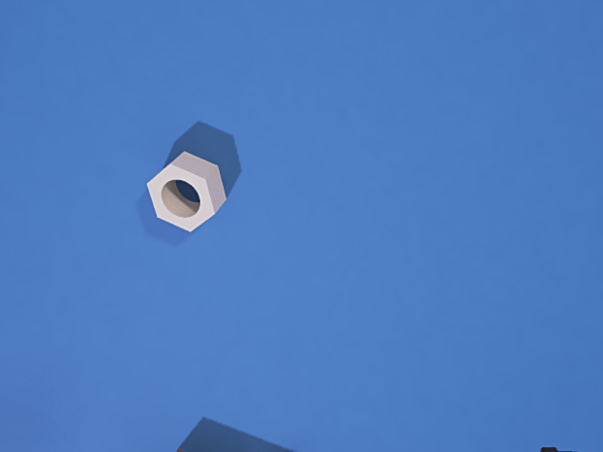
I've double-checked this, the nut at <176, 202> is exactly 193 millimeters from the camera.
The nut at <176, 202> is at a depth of 193 millimeters.
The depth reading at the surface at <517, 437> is 214 millimeters.
